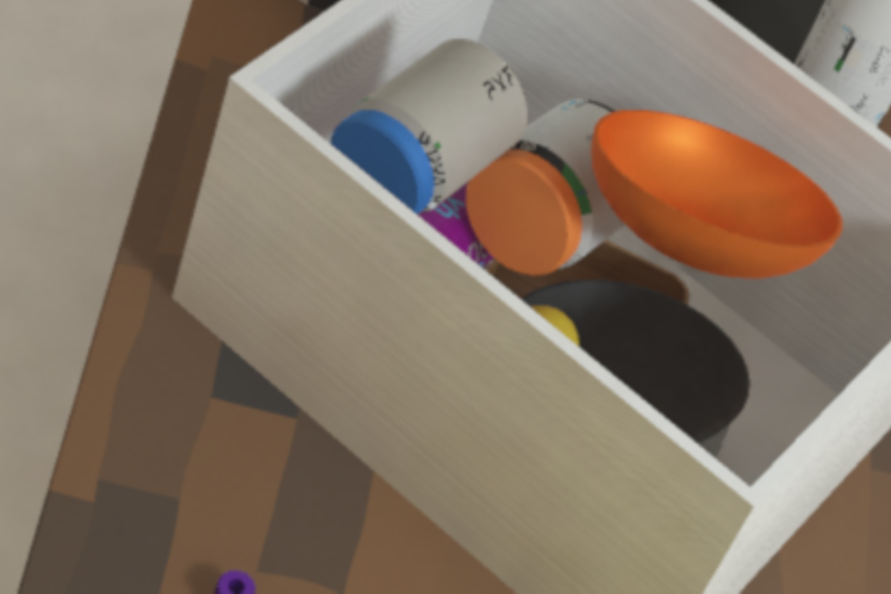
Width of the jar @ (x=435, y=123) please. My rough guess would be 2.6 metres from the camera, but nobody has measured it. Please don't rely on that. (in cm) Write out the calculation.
Distance ≈ 156.2 cm
Edges: (396, 75), (475, 175)
Size in the image = √((475 - 396)² + (175 - 75)²) = 127 px
Focal length ≈ 2570 px
True size = distance · size in the image / focal length = 156.2 · 127 / 2570 = 7.7 cm
